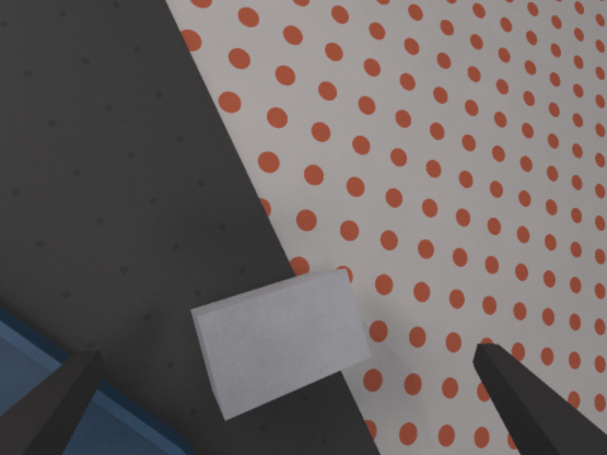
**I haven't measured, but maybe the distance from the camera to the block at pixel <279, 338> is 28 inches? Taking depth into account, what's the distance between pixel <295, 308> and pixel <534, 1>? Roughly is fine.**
About 13 inches.

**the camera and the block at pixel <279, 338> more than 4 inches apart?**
Yes.

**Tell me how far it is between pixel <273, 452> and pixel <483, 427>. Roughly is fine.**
About 6 inches.

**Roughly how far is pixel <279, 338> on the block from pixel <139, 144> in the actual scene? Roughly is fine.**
About 5 inches.

